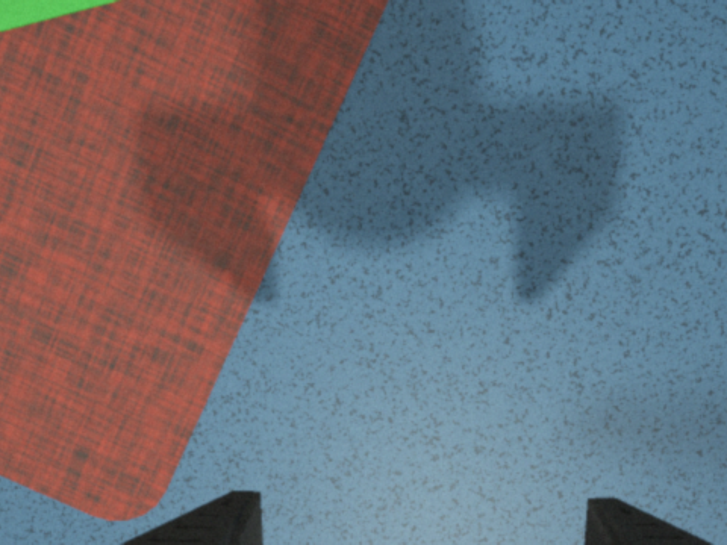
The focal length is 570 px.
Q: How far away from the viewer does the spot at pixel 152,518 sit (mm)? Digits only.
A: 182
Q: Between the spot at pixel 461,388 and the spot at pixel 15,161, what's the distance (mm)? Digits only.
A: 143
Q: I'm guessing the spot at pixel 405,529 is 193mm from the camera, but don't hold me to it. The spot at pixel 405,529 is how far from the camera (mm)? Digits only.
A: 177
